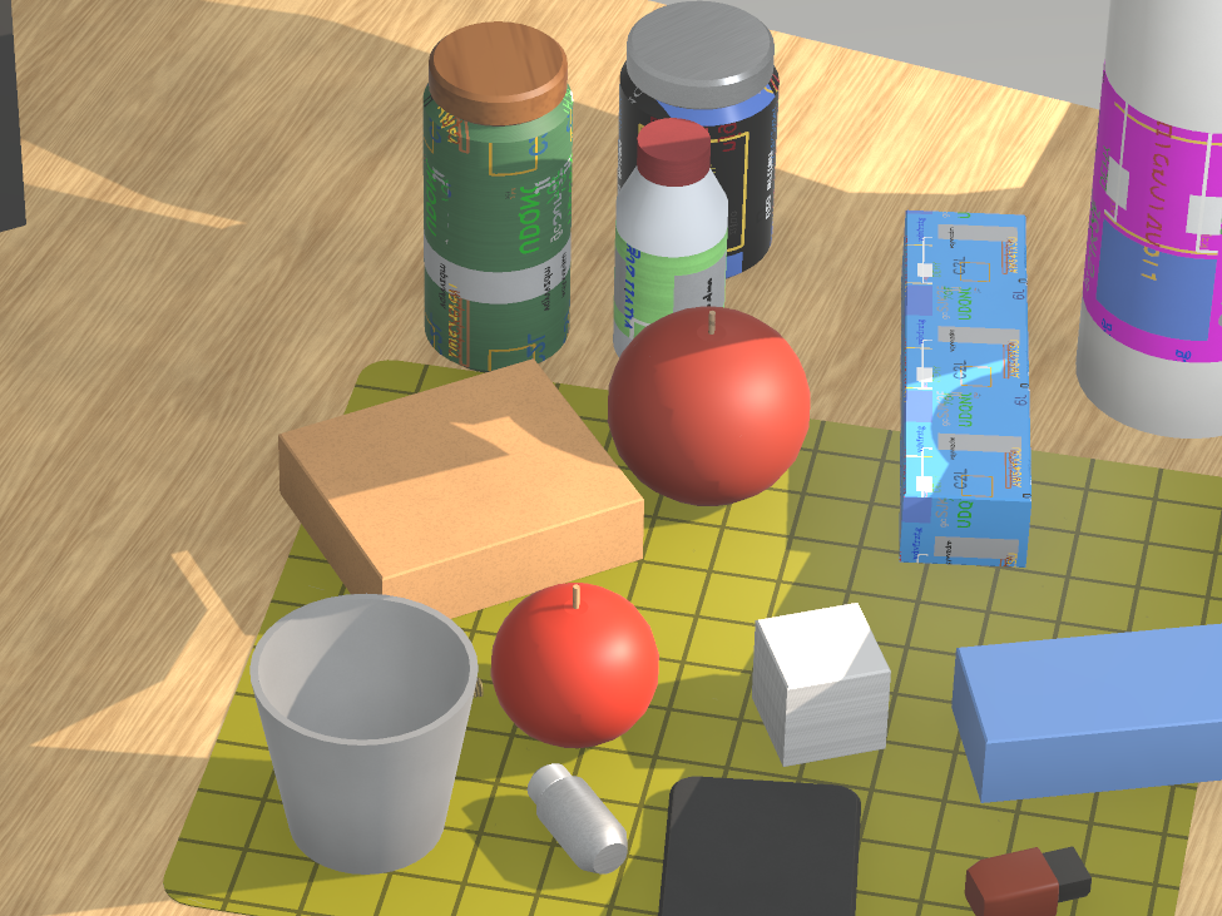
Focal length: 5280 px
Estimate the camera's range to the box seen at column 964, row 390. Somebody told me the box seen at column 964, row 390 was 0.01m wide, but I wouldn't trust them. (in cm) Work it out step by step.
True size ≈ 5.1 cm
Edge pixels: (901, 388), (1028, 389)
Size in pixels = √((1028 − 901)² + (389 − 388)²) = 127 px
Depth = focal length × true size / size in pixels = 5280 × 5.1 / 127 = 212.0 cm
